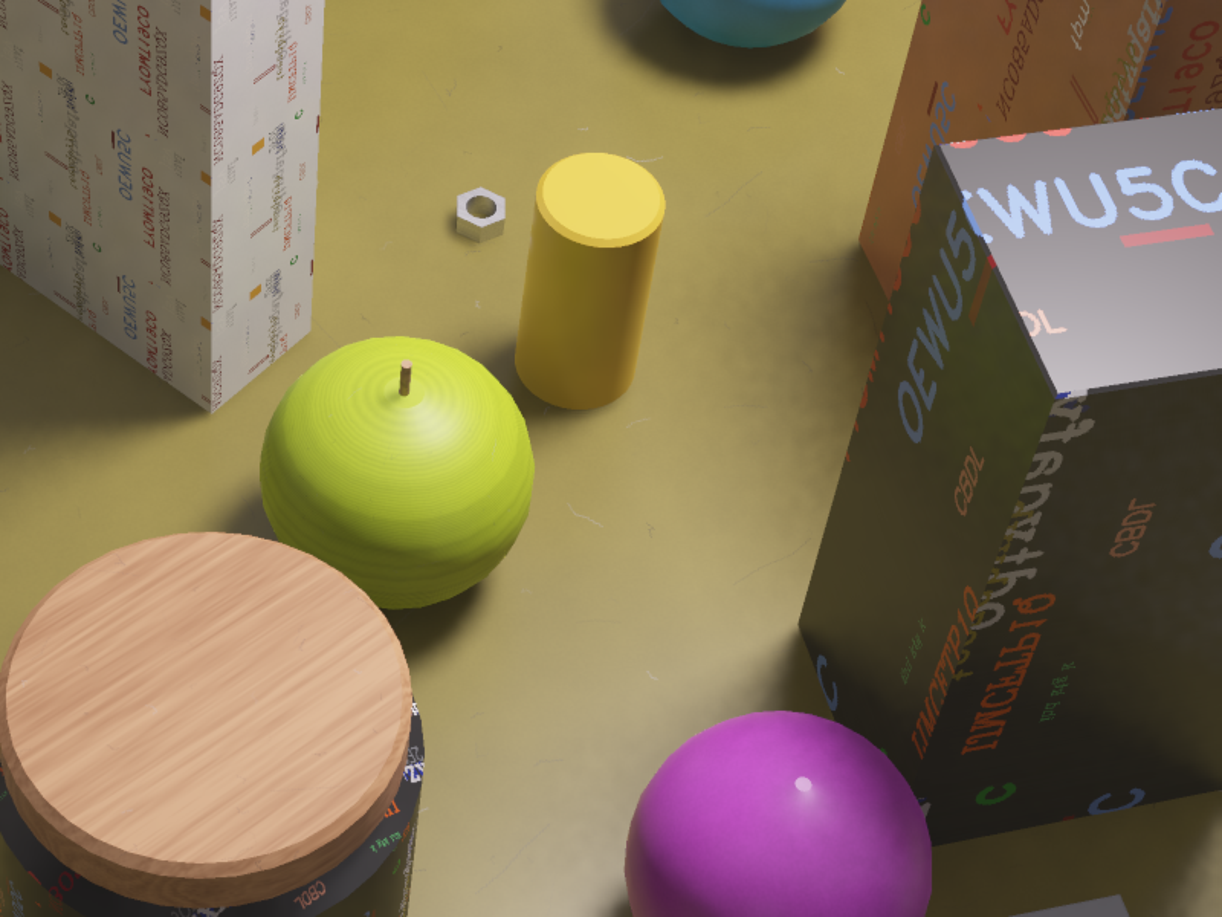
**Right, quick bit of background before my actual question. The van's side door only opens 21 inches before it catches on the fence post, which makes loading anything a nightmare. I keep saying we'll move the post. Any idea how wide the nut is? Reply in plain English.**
The width of the nut is 0.5 inches.

